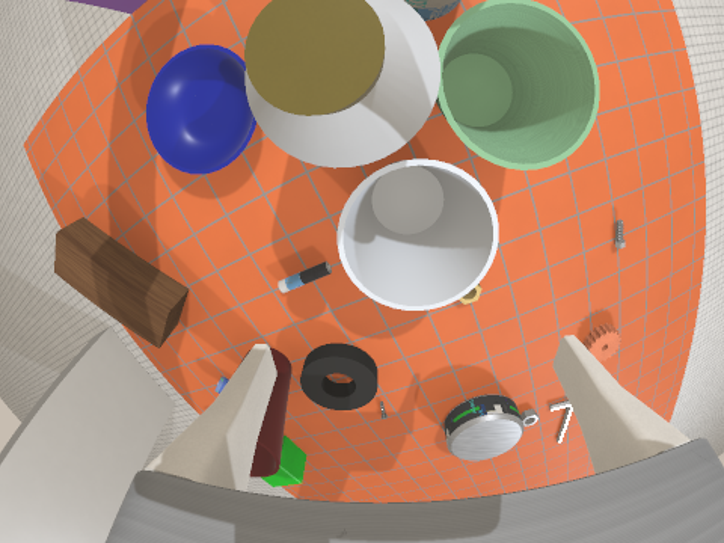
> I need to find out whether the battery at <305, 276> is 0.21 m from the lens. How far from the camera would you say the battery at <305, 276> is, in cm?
Approximately 26.1 cm.
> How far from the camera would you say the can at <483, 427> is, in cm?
Maybe 30.1 cm.
